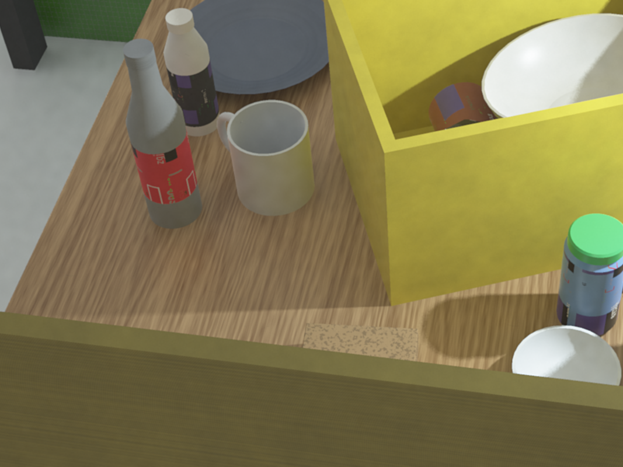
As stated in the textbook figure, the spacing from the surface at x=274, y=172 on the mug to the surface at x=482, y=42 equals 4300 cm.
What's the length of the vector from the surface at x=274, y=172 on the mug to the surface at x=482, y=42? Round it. It looks closer to 28 cm, so I'd double-check that 4300 cm.
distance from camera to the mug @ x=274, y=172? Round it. 130 cm
